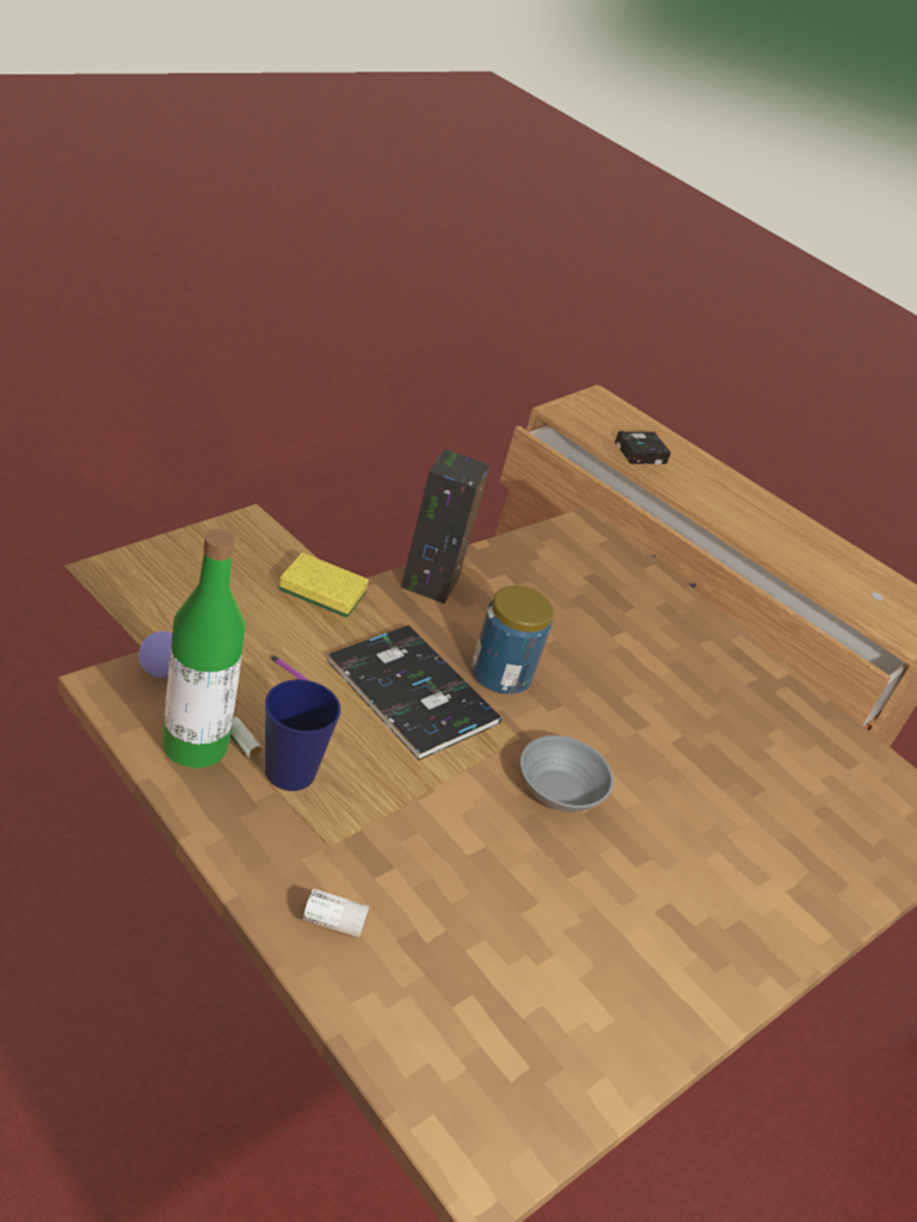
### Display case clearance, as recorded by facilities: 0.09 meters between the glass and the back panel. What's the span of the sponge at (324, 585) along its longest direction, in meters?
0.11 meters

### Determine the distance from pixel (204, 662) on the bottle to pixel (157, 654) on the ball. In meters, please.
0.18 meters

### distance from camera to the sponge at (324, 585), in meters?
1.63 meters

